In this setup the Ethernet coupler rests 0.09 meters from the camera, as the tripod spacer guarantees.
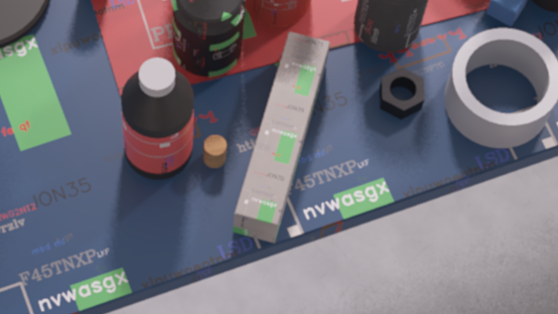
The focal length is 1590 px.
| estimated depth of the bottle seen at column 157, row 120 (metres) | 1.35 |
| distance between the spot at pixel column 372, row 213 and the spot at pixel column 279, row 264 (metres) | 0.91 |
